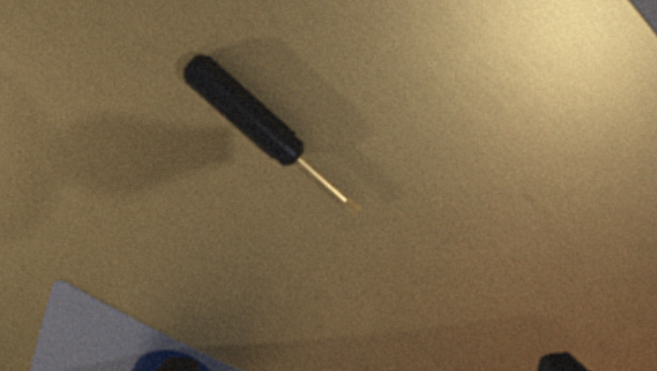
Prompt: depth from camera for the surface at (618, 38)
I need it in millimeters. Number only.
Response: 301

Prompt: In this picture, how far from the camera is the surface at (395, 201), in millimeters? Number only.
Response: 347

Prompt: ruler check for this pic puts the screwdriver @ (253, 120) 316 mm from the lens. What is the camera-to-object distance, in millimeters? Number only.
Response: 316

